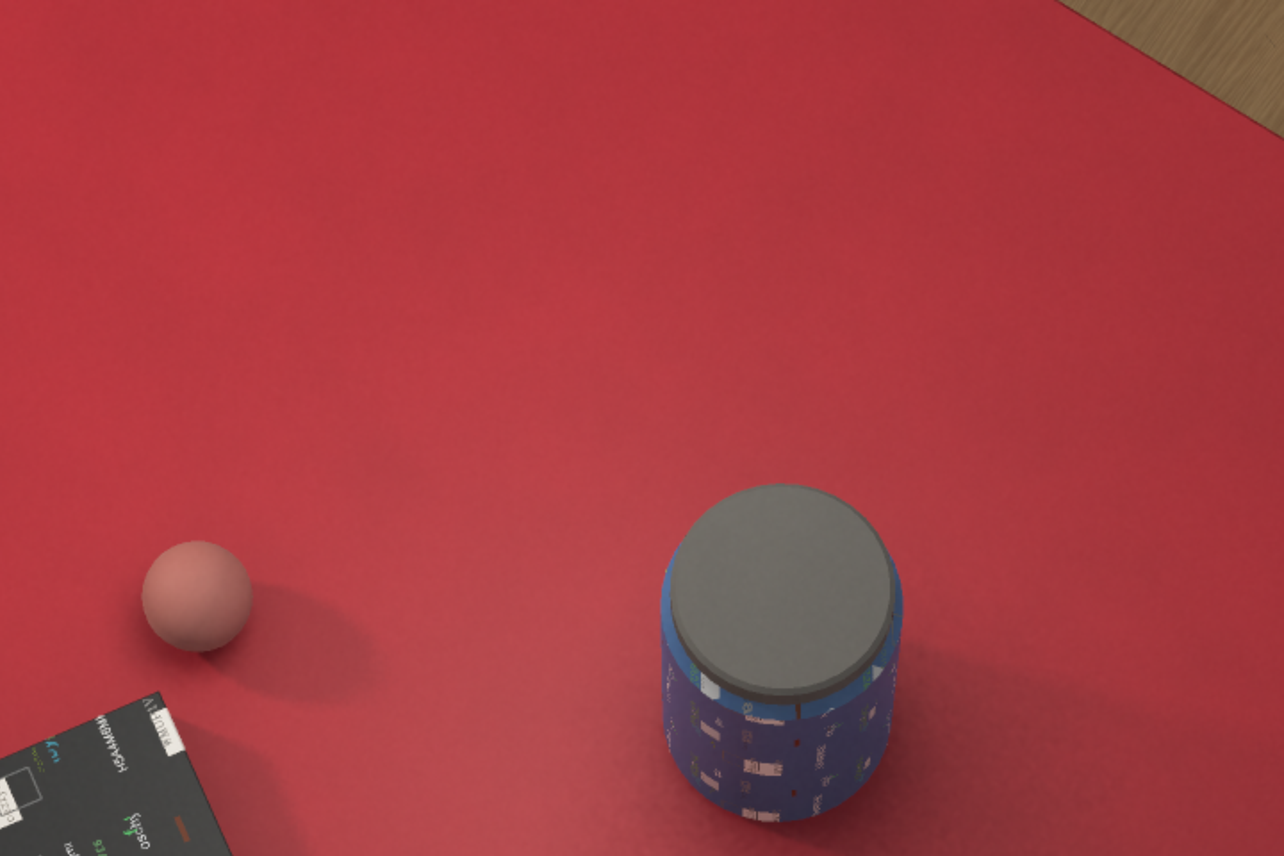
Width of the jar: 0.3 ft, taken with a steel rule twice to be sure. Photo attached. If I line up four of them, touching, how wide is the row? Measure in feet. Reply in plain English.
That would be 1.2 ft.

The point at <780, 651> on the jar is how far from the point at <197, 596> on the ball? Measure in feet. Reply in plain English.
The direct distance between the point at <197, 596> on the ball and the point at <780, 651> on the jar works out to 0.9 ft.

